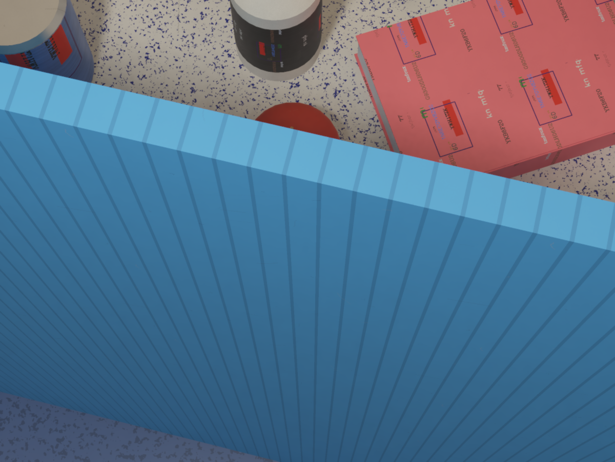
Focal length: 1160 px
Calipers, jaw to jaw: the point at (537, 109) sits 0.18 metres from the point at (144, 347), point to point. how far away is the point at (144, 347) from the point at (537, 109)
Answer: 0.18 metres
